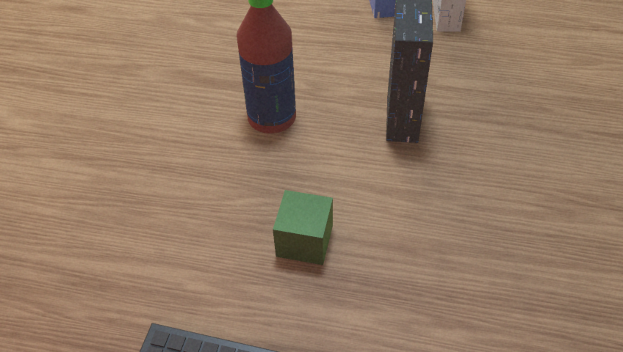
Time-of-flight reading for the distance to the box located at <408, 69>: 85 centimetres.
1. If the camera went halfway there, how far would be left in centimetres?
42.5 centimeters
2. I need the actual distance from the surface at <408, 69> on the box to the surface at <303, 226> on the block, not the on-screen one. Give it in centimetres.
roughly 23.3 centimeters
